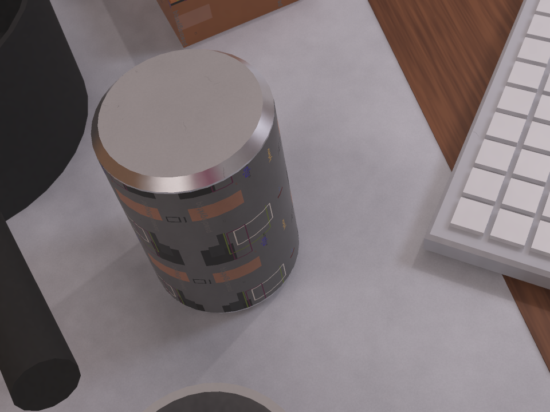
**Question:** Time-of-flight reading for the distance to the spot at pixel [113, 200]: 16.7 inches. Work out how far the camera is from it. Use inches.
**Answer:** 16.7 inches.

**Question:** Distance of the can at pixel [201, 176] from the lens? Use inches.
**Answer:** 11.3 inches.

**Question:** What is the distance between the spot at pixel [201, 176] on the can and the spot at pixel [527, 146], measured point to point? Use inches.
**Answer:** 7.3 inches.

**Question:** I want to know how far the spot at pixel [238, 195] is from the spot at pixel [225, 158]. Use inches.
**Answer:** 0.7 inches.

